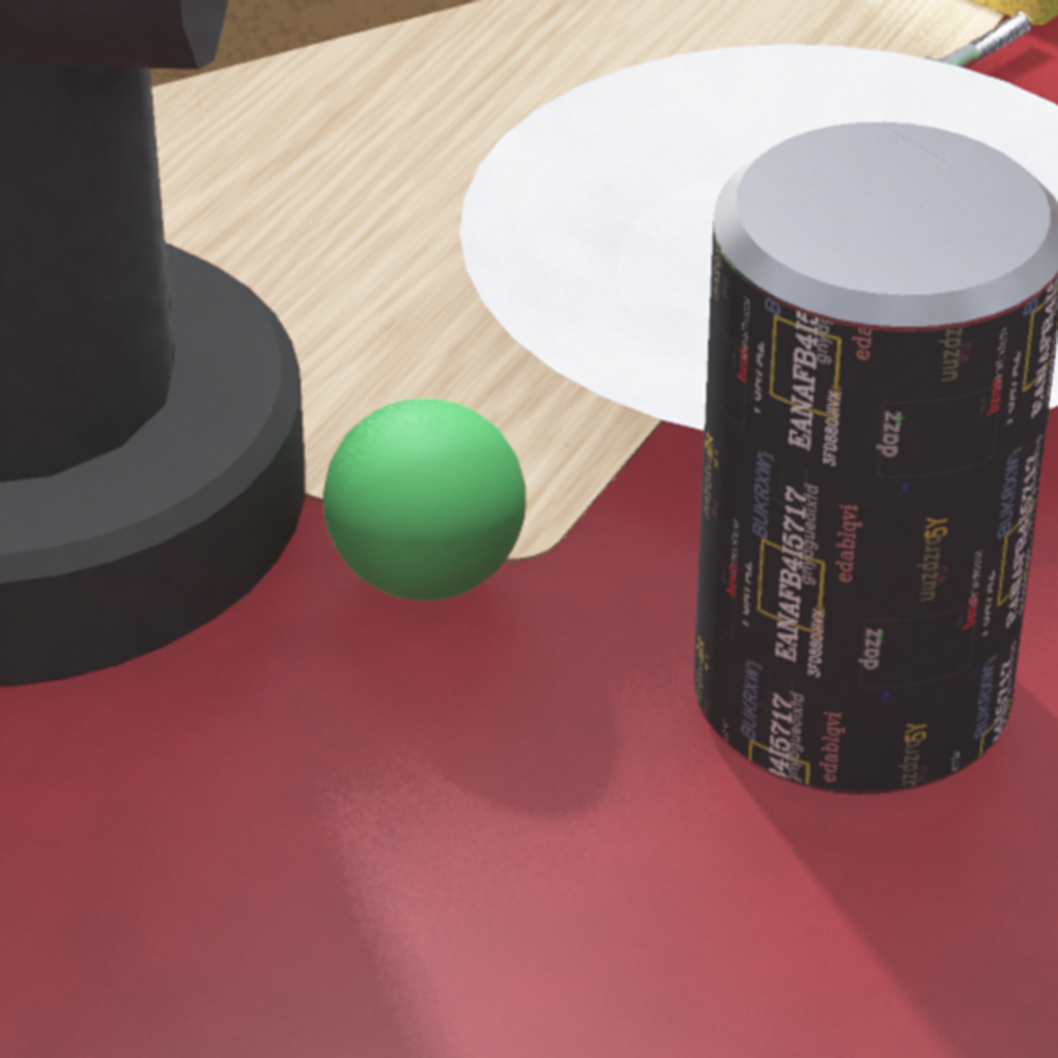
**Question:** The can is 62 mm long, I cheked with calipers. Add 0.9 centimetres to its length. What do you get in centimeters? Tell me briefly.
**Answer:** Going by the figure you gave, it's 7.1 centimetres.

